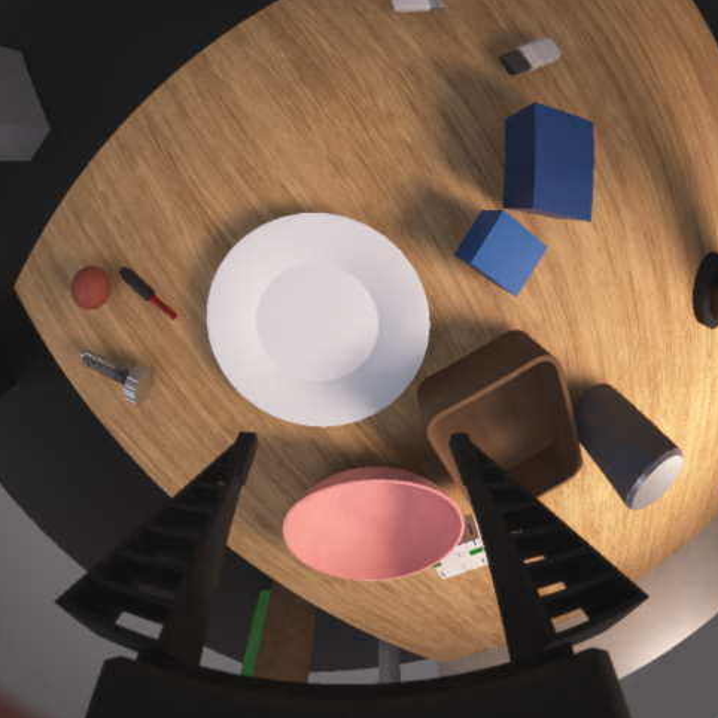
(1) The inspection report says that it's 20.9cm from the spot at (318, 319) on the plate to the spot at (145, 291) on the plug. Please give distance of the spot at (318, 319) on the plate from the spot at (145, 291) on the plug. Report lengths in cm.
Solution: 20.9cm
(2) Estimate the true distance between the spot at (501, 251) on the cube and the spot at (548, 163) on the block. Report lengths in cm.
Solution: 9.5cm
